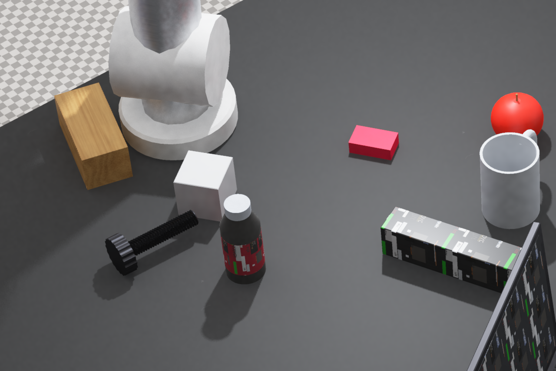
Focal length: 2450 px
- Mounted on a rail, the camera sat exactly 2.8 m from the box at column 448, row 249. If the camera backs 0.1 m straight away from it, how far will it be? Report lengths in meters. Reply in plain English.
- Going by the figure you gave, it's 2.9 m.
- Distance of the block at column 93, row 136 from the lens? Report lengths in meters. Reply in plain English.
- The camera sees the block at column 93, row 136 at a depth of 3 m.
